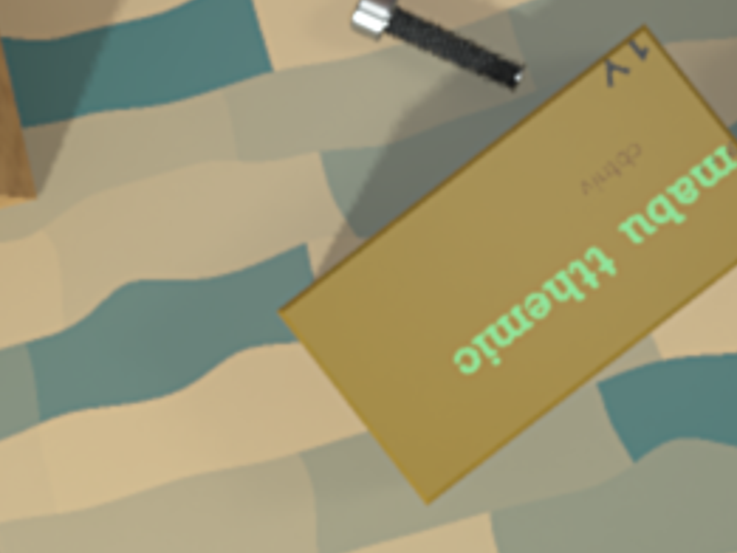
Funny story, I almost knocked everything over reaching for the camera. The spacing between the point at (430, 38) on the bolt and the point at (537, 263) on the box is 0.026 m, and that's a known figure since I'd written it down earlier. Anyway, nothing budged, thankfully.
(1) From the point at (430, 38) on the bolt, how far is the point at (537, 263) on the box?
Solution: 0.026 m
